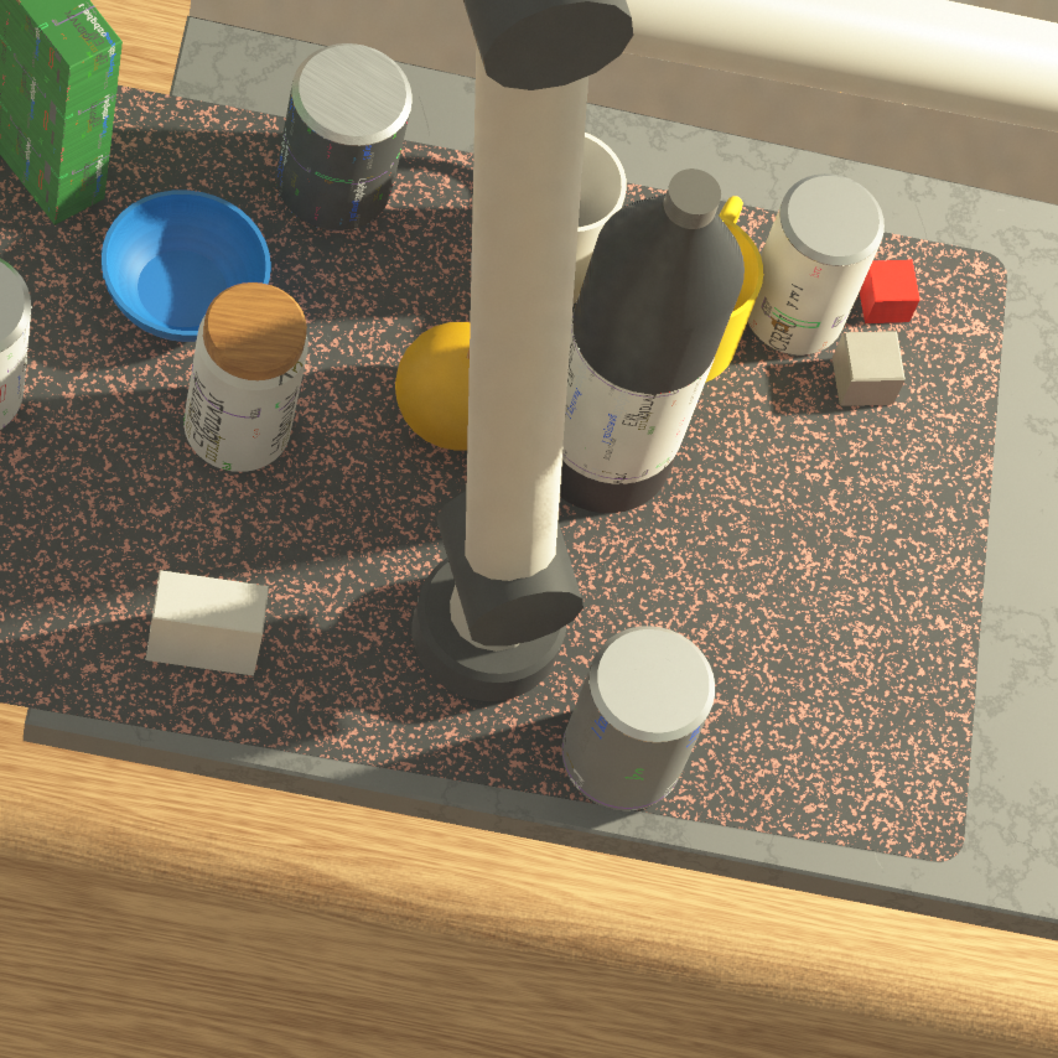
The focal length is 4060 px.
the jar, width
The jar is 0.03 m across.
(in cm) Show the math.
True size: about 3.0 cm (your figure)
No estimate is needed, so the answer is 3.0 cm.
